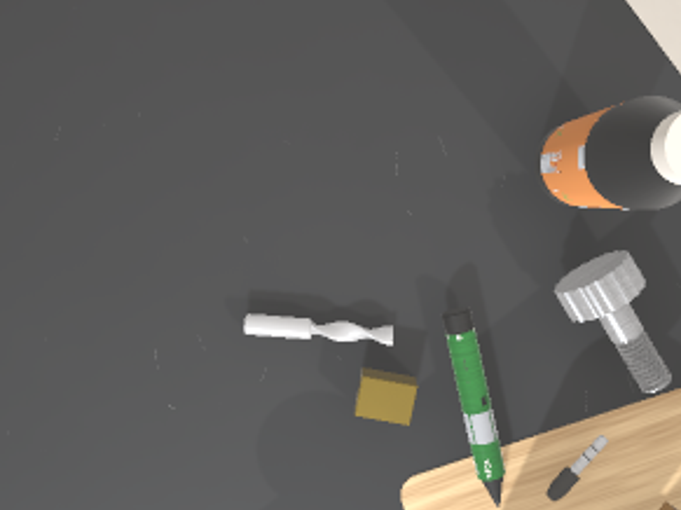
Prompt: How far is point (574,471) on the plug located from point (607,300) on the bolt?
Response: 11.9 centimetres

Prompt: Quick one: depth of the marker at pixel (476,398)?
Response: 40.2 centimetres

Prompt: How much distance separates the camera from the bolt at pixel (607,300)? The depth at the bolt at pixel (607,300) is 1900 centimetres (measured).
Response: 1900 centimetres can't be right. It looks like about 36.6 centimetres.

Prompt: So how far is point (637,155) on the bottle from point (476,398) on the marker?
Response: 18.5 centimetres

